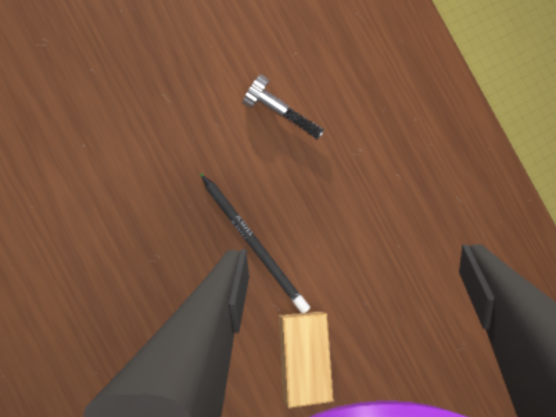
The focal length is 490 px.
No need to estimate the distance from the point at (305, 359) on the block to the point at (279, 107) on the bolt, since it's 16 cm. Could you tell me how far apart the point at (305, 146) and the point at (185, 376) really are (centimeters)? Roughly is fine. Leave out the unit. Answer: 27
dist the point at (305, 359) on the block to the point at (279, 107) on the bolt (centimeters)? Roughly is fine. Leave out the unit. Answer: 16
